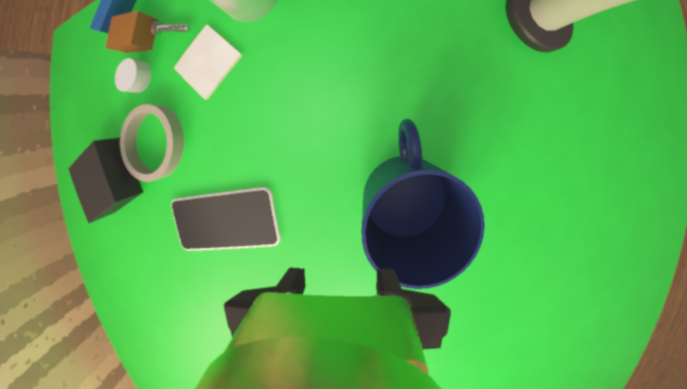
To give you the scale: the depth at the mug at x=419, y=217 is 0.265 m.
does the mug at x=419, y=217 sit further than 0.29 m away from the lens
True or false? false
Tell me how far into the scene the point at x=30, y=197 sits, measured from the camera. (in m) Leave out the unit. 0.311
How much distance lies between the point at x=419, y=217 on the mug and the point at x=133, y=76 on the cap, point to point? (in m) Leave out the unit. 0.324
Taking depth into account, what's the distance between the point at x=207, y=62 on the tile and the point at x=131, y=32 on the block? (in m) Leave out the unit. 0.096
